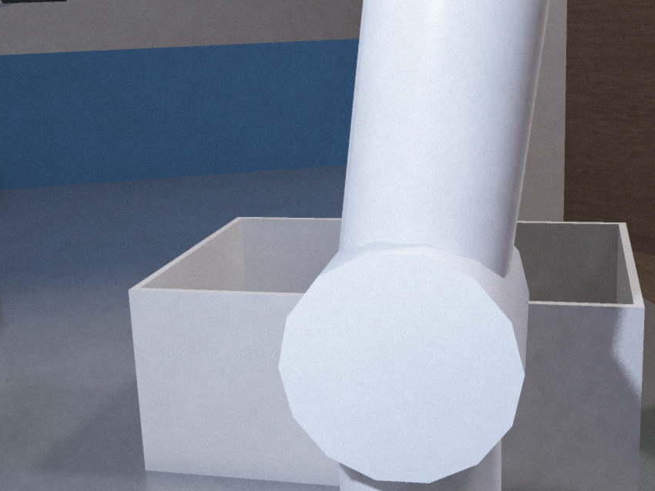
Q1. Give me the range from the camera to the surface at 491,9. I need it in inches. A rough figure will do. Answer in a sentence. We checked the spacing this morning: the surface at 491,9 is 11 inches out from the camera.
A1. No need to estimate: it's 11 inches.

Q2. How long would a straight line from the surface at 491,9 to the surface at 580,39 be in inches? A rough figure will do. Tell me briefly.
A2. Straight line: 140 inches.

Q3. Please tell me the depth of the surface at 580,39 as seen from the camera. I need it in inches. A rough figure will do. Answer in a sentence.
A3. The depth is 143 inches.

